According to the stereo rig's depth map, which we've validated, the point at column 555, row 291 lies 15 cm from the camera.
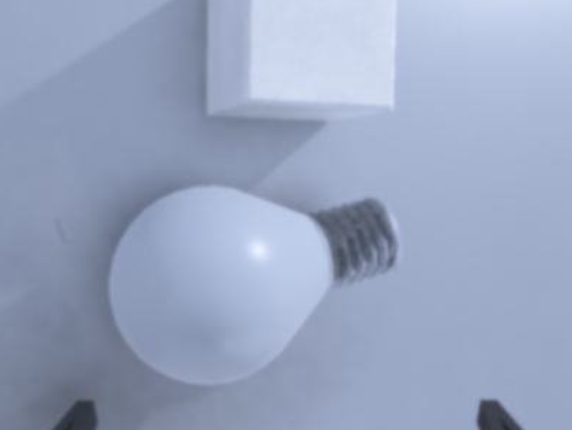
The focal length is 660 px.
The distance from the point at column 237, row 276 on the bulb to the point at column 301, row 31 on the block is 3.8 cm.
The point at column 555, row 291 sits 15 cm from the camera.
